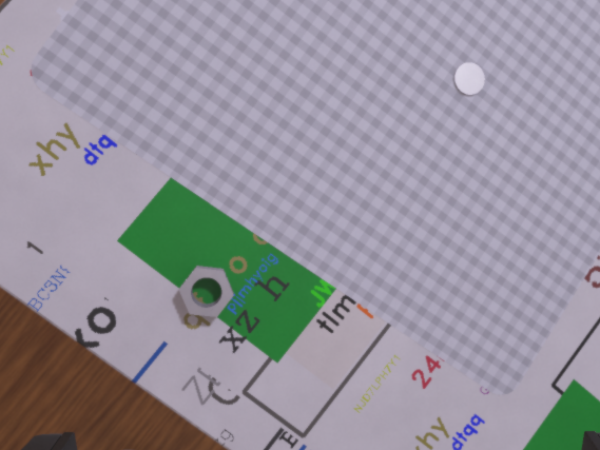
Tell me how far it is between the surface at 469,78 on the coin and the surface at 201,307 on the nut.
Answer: about 26.3 cm
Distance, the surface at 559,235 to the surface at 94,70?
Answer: about 37 cm
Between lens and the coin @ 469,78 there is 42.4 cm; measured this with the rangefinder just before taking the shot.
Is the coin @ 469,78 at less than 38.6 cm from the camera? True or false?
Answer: false
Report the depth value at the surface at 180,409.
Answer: about 40.1 cm
